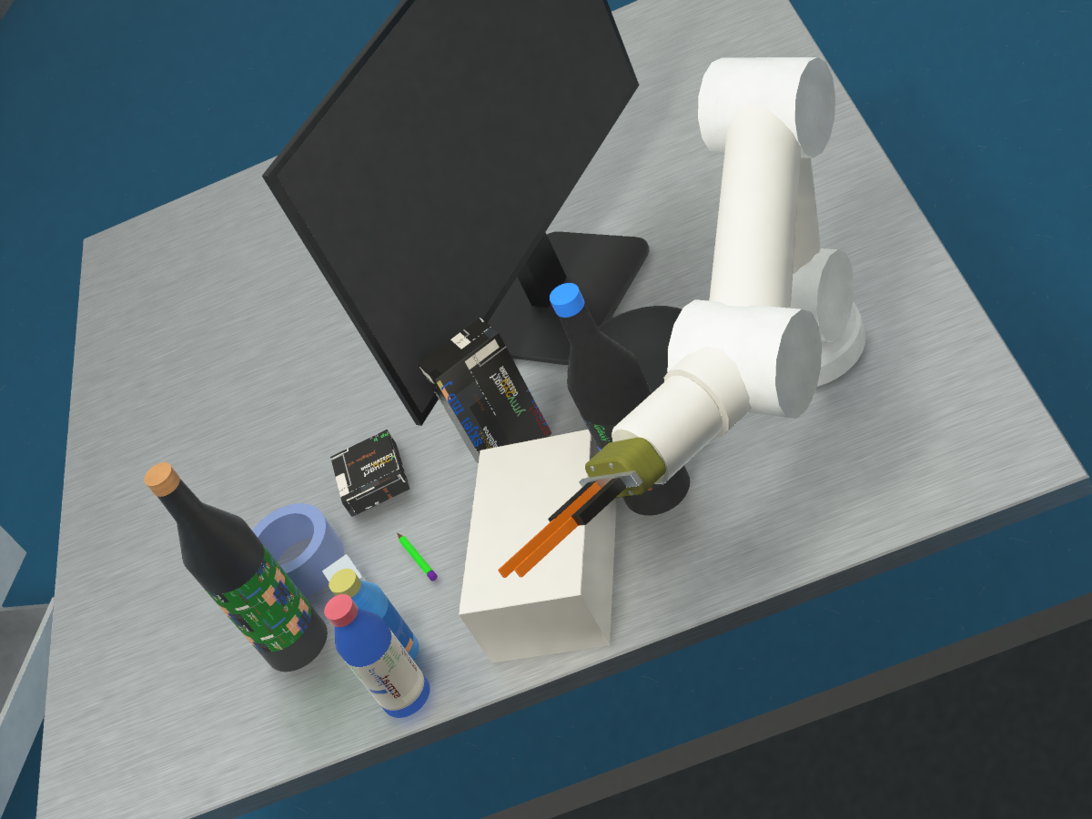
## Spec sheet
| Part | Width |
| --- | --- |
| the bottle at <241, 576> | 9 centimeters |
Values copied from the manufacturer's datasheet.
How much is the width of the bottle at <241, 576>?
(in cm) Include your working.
Real size = 9.0 cm (as stated)
No estimate is needed, so the answer is 9.0 cm.
